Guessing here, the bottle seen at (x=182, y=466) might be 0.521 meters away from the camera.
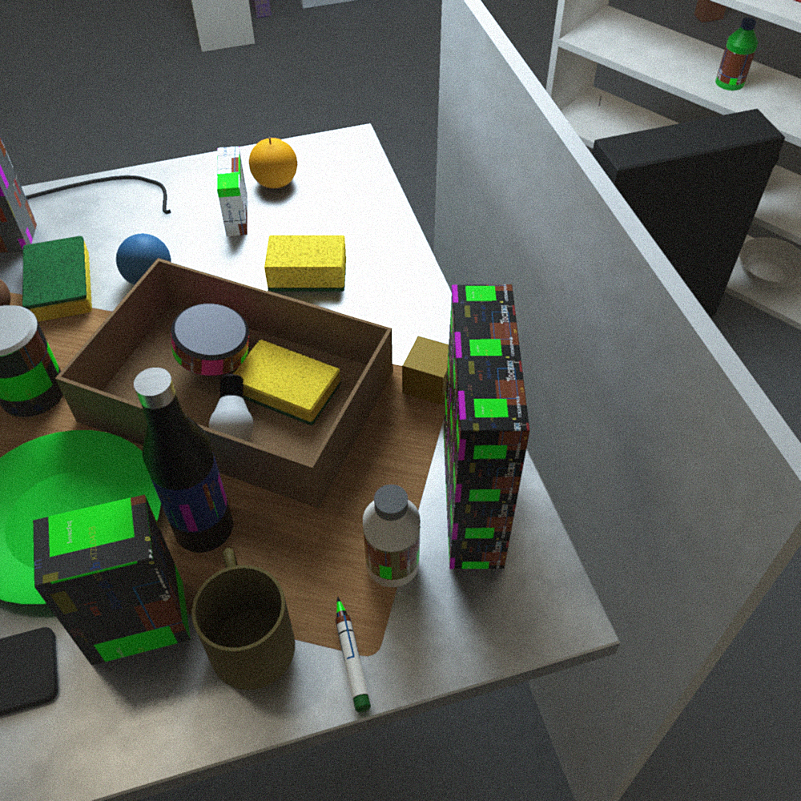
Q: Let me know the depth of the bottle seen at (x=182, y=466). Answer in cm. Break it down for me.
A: Actual span ~ 5.8 cm
Opposite edges: (147, 470), (211, 449)
Span in the image = sqrt((211 - 147)**2 + (470 - 449)**2) = 67 px
Focal length ~ 880 px
Distance = focal length * actual span / span in the image = 880 * 5.8 / 67 = 76.2 cm
